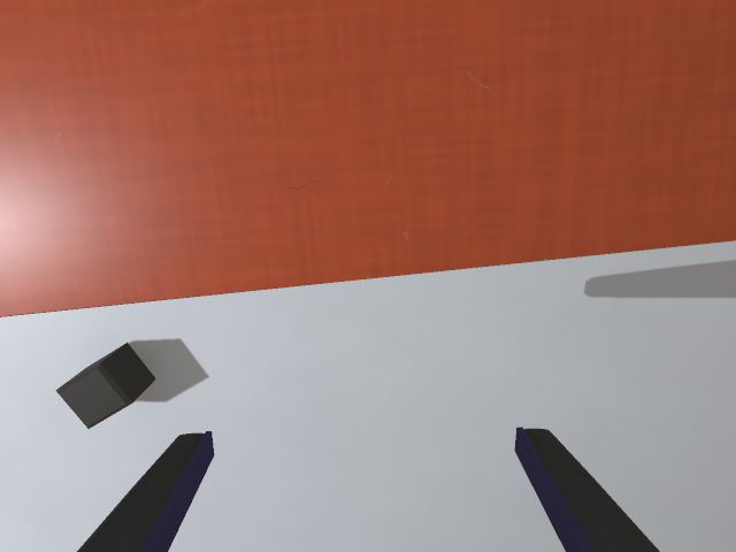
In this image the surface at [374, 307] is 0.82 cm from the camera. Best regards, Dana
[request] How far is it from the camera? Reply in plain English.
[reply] I think there's been a mix-up: it looks like 18.6 cm, not 0.82 cm.
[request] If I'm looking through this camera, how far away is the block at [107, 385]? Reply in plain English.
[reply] Maybe 17.1 cm.
